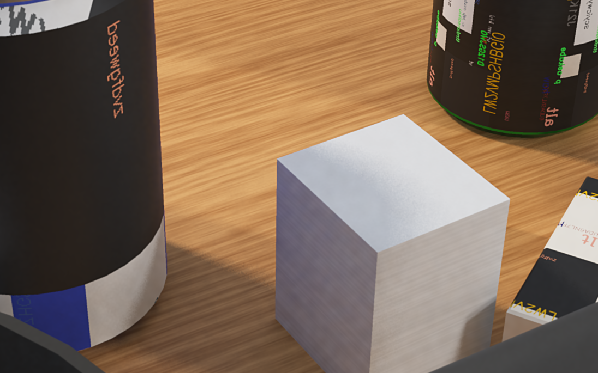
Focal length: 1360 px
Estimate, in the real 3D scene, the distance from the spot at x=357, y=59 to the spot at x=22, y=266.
Roughly 7.9 inches.

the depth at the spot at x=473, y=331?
Roughly 14.9 inches.

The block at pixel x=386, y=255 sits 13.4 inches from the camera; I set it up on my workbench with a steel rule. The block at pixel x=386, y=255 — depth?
13.4 inches.

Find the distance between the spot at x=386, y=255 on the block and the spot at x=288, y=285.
Roughly 2.2 inches.

